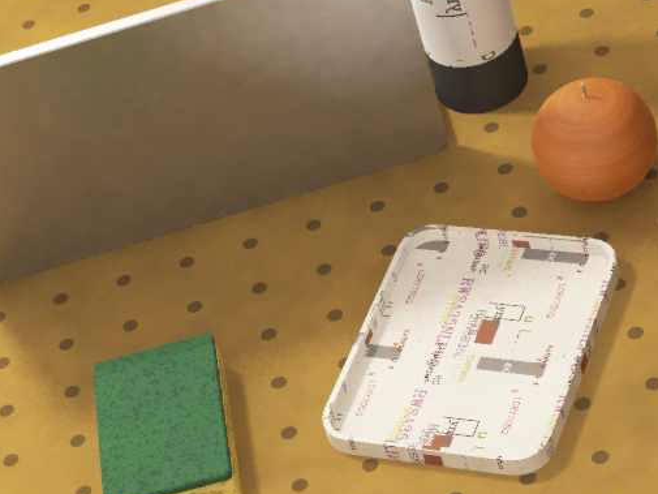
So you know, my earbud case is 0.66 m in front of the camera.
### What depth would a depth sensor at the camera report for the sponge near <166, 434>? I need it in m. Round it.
1.4 m

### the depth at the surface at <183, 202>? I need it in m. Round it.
1.5 m

